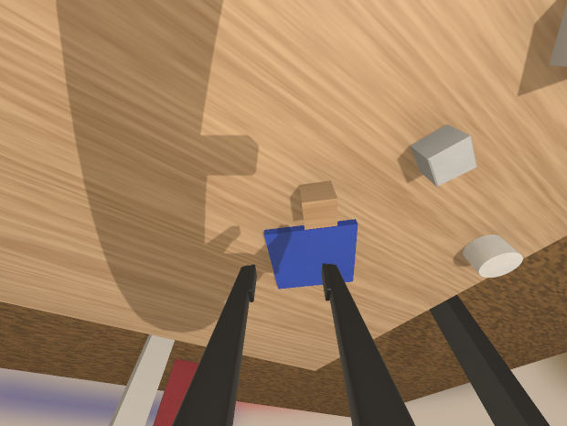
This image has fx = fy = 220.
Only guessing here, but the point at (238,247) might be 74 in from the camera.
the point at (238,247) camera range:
10 in
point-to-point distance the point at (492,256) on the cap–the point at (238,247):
10 in
